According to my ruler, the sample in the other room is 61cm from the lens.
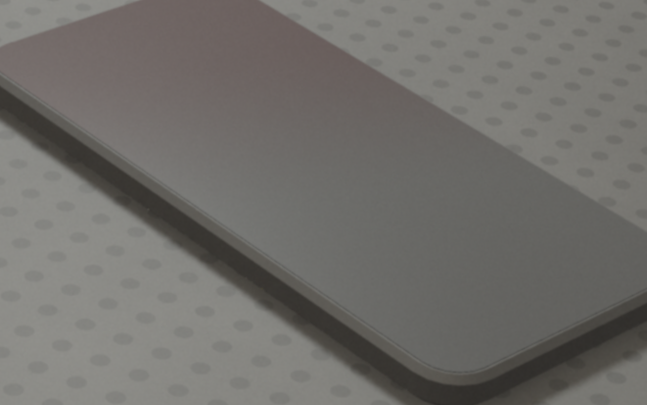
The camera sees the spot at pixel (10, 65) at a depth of 59cm.
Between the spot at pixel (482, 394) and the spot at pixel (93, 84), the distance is 13.1cm.
